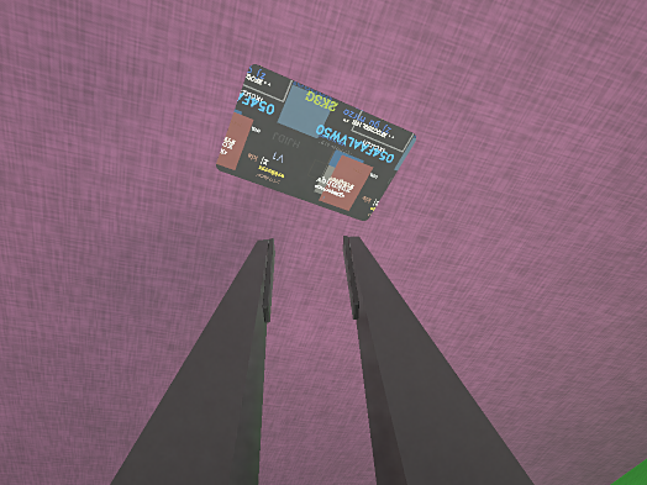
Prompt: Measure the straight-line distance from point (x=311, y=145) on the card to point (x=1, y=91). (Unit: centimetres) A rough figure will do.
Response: around 14 centimeters

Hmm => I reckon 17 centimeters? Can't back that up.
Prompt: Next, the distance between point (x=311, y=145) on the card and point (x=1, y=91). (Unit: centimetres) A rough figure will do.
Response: around 14 centimeters

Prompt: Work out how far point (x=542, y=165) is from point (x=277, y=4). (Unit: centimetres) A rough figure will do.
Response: around 15 centimeters

